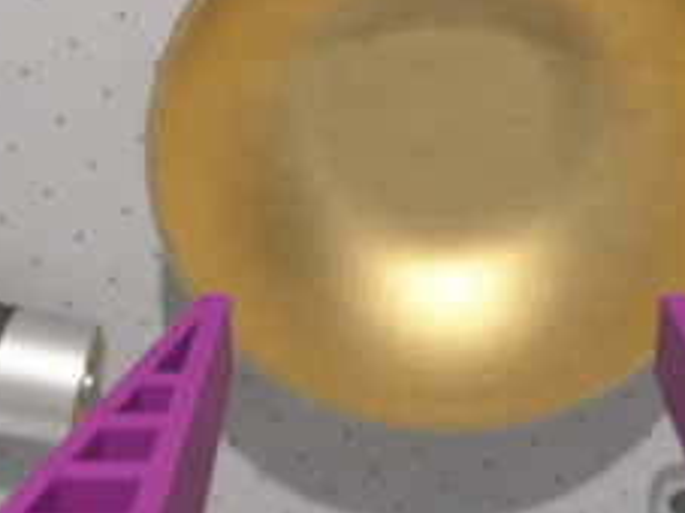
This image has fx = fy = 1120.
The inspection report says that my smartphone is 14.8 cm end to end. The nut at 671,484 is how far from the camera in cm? about 32.6 cm
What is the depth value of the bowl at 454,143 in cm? about 28.8 cm
